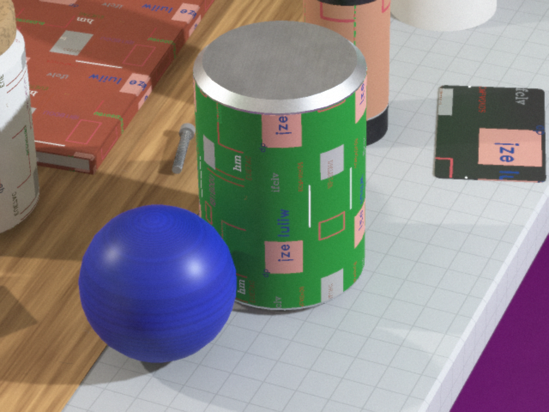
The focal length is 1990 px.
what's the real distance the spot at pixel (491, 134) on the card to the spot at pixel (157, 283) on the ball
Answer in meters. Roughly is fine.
0.25 m.
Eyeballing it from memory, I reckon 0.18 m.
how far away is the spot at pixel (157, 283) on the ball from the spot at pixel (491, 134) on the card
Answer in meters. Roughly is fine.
0.25 m.
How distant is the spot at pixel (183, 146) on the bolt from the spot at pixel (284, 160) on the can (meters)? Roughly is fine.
0.16 m.
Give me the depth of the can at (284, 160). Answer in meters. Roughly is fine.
0.83 m.
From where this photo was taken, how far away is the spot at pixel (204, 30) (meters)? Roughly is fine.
1.08 m.
